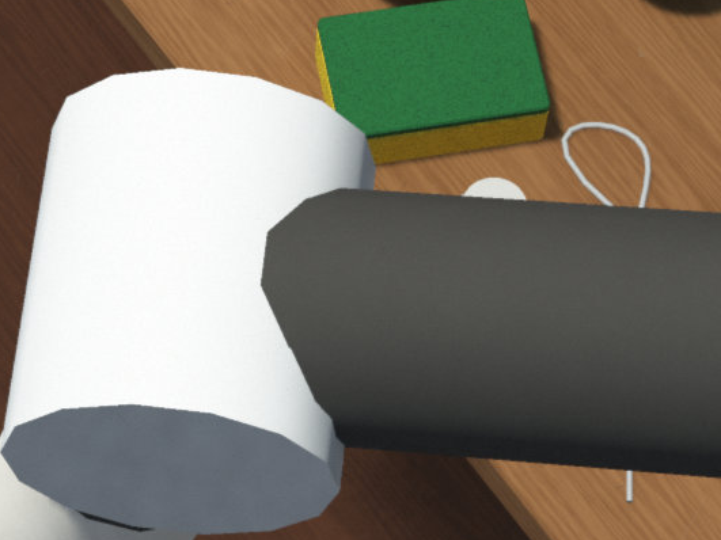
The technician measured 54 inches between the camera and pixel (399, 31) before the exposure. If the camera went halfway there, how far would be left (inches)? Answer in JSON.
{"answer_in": 27}
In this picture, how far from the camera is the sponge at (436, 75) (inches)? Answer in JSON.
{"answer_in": 53.7}
